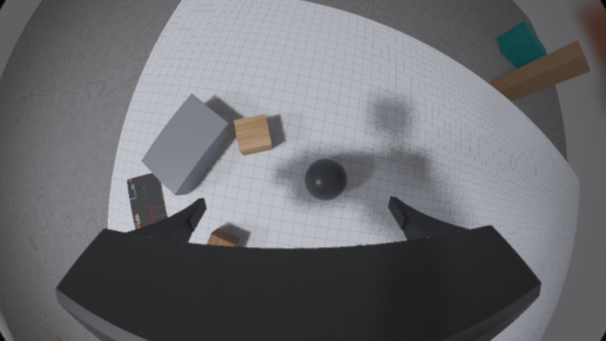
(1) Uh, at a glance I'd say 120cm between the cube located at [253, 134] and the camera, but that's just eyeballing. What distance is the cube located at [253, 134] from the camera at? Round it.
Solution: 20cm
